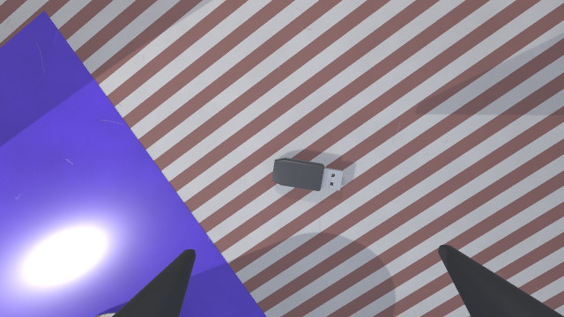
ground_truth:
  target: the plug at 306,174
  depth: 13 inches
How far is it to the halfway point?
6.5 inches.
